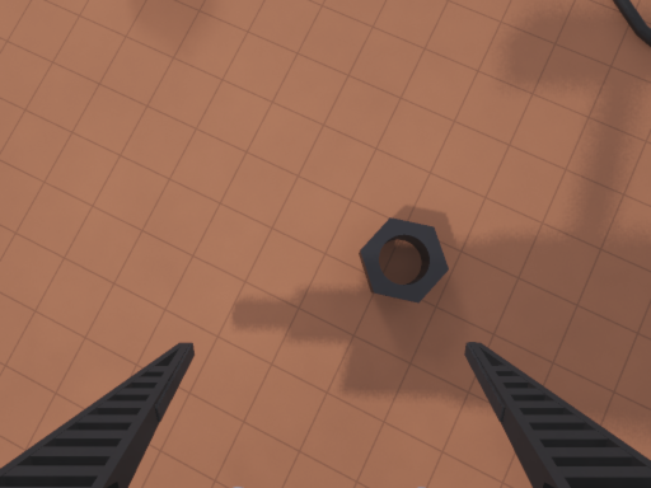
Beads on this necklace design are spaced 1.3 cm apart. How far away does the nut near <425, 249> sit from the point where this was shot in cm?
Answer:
around 16.3 cm
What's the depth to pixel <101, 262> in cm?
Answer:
around 18.3 cm
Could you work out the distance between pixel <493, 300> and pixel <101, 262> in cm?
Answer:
around 18.1 cm
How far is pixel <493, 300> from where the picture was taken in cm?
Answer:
around 17.3 cm
